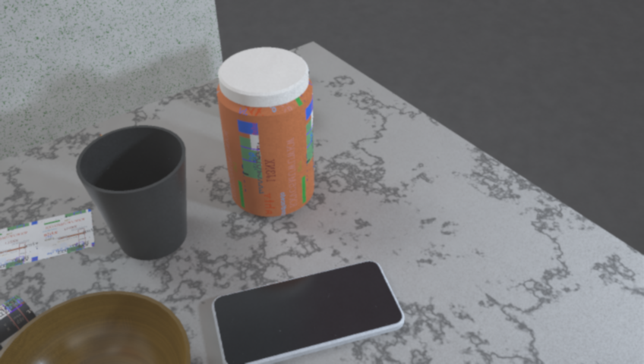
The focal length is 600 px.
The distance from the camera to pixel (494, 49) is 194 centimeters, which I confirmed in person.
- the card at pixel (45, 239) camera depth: 41 centimeters
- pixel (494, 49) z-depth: 194 centimeters
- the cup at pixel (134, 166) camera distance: 41 centimeters
